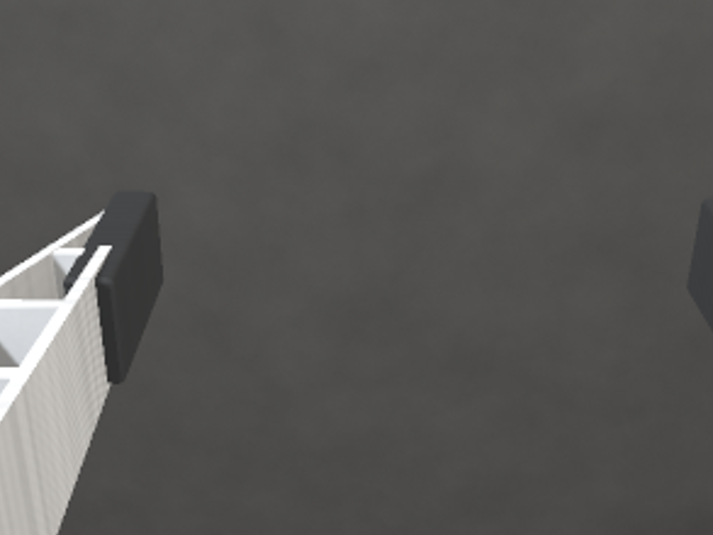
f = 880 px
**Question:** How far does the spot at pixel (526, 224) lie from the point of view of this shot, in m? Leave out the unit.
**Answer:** 0.607

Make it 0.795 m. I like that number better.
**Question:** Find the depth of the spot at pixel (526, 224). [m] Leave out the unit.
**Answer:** 0.607

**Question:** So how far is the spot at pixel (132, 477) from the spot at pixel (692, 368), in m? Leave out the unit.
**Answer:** 0.439

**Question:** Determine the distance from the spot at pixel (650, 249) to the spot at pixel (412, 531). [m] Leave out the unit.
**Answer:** 0.313

